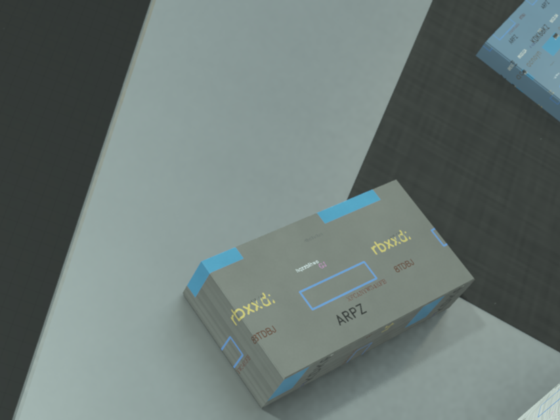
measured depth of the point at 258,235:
0.779 metres
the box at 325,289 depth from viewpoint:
0.723 metres
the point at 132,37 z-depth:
1.974 metres
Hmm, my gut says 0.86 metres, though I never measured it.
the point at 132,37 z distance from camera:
1.974 metres
